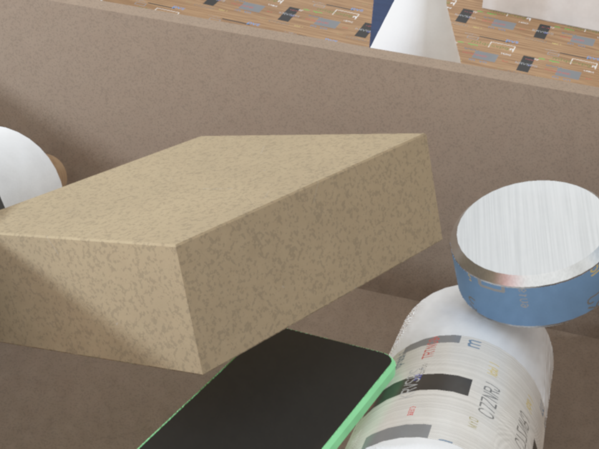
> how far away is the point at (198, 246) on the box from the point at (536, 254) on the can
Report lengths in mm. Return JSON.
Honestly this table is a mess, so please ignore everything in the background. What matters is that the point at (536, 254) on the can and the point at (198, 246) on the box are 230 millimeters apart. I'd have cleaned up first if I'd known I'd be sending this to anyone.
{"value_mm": 230}
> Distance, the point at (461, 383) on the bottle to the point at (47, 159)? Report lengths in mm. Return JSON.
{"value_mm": 333}
